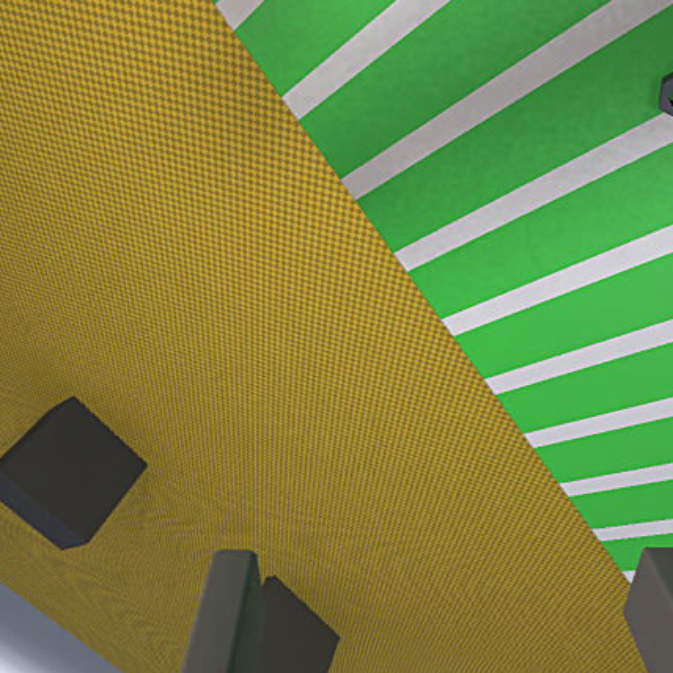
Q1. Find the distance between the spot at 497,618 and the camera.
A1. roughly 210 cm

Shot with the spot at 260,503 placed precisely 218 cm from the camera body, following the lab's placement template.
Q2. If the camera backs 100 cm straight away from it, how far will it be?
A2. 318 cm

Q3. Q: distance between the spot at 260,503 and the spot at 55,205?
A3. roughly 122 cm

